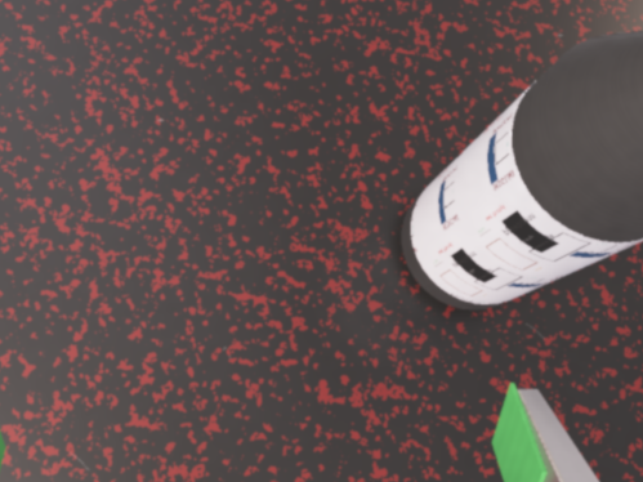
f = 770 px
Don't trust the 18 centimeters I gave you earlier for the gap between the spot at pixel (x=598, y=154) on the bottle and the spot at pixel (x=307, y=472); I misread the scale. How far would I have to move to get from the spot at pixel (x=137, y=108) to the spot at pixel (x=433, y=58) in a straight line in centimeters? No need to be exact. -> 16
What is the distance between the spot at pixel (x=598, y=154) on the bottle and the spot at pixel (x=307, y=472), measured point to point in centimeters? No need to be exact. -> 19
